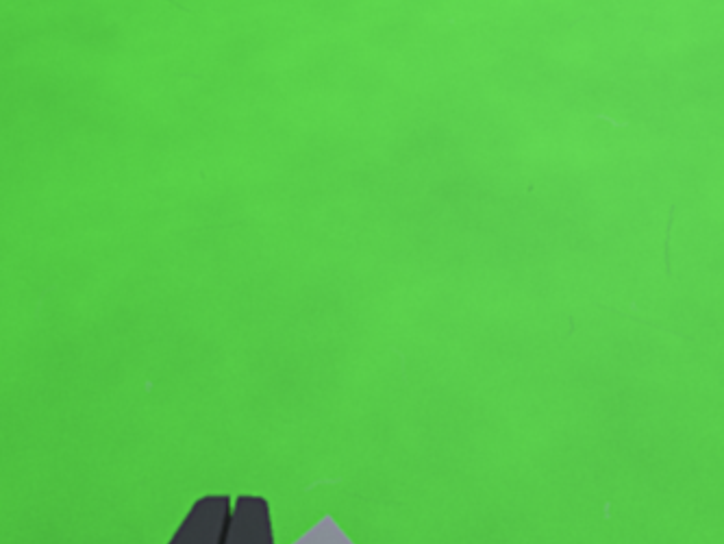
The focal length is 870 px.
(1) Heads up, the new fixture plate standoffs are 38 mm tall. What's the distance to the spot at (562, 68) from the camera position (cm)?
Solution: about 28.8 cm
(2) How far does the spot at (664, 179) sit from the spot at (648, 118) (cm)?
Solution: about 2.6 cm
